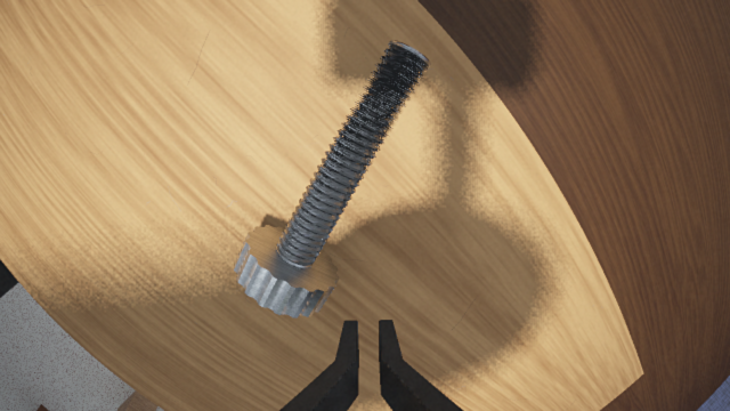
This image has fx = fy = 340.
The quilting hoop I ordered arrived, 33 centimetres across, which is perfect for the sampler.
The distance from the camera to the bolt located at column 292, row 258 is 11.7 centimetres.
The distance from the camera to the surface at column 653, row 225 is 15.4 centimetres.
